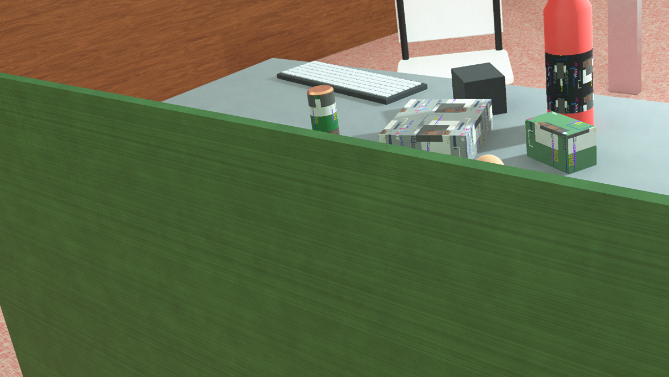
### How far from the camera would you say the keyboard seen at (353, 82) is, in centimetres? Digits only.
218.6

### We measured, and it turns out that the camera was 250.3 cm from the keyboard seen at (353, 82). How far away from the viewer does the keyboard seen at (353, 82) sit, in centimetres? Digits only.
250.3

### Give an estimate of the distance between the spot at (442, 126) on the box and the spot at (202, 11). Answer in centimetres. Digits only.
418.1

